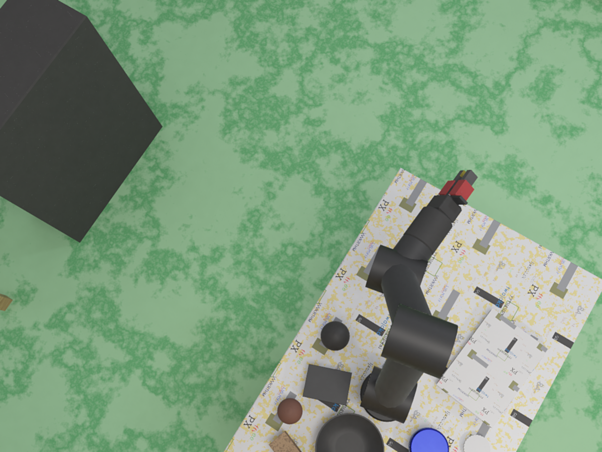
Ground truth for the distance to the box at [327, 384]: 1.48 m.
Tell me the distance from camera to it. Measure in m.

1.48 m.

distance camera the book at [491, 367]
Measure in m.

1.47 m.

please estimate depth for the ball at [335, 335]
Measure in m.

1.47 m.

